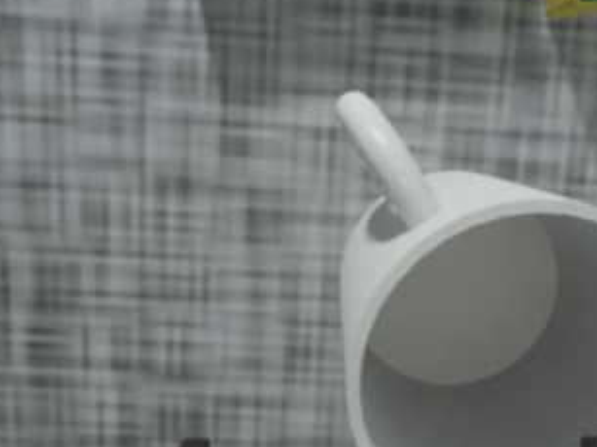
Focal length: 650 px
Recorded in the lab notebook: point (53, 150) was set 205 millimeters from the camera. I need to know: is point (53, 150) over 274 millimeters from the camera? No
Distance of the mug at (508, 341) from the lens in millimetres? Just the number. 203
